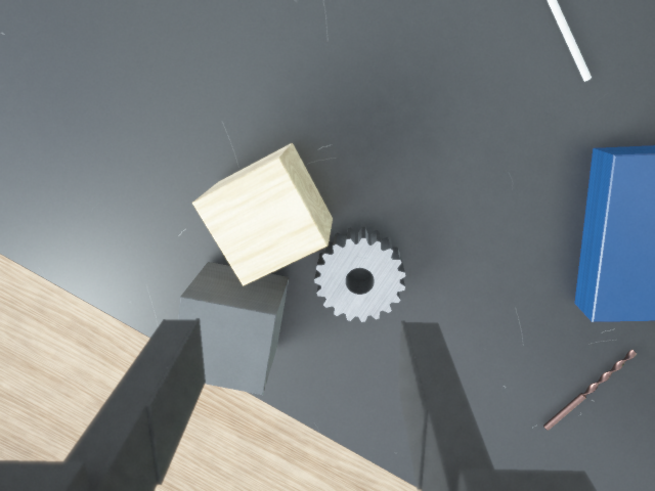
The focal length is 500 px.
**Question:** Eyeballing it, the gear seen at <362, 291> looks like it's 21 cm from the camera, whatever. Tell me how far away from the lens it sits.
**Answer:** It's roughly 25.1 cm from the lens.

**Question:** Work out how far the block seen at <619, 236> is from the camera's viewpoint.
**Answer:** 22.7 cm from the camera.

